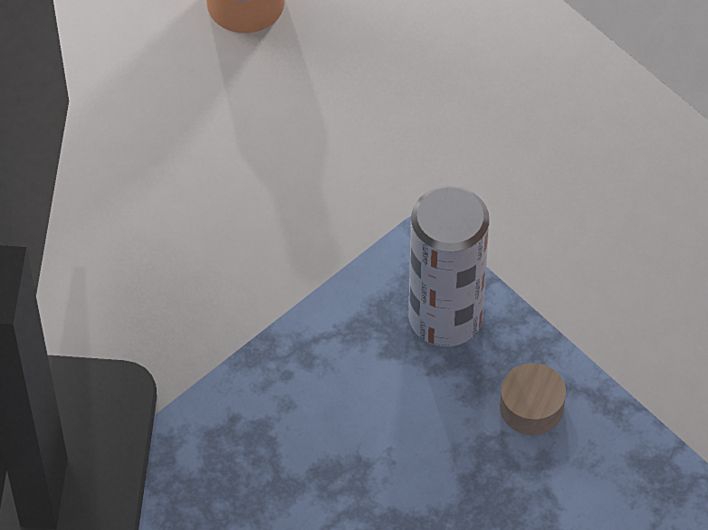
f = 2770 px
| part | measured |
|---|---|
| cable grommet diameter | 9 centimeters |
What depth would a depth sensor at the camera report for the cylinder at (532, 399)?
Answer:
192 centimeters
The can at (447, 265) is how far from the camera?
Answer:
187 centimeters
